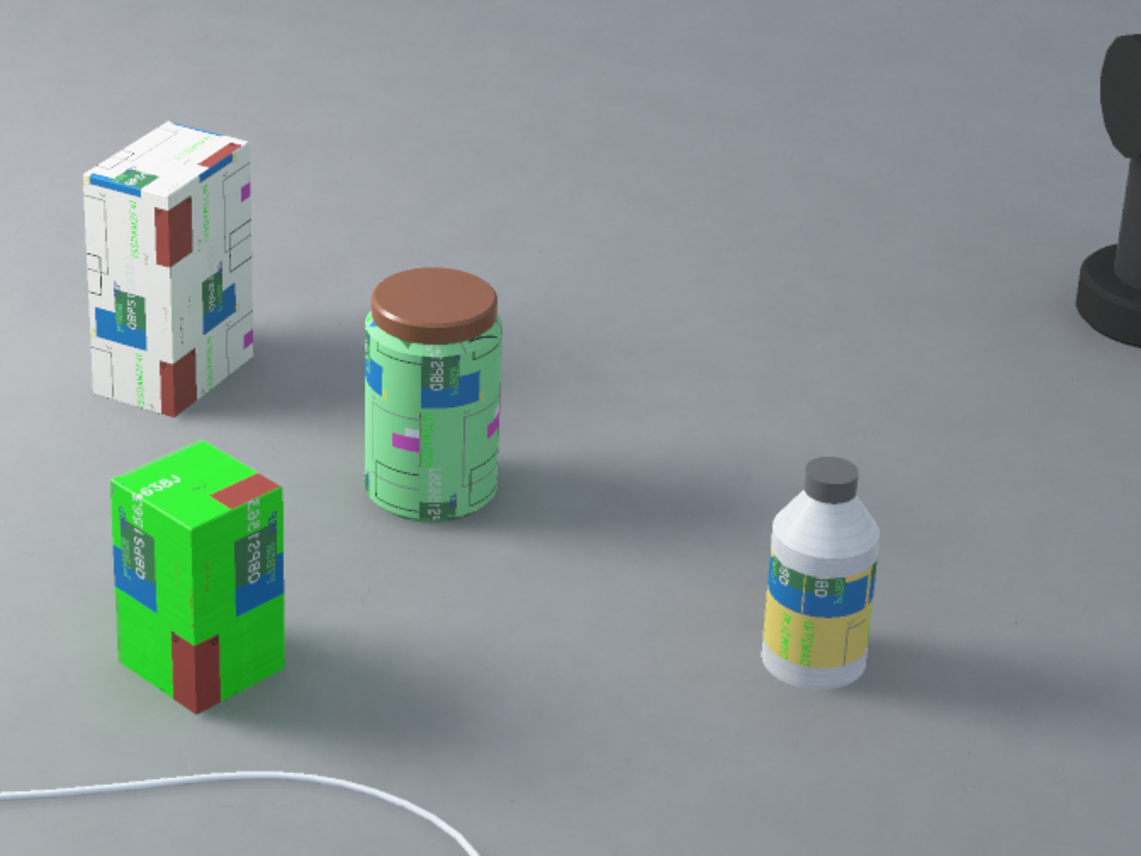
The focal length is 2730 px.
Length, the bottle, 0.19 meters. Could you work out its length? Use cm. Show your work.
True span ≈ 19.0 cm (given)
So the length is 19.0 cm.
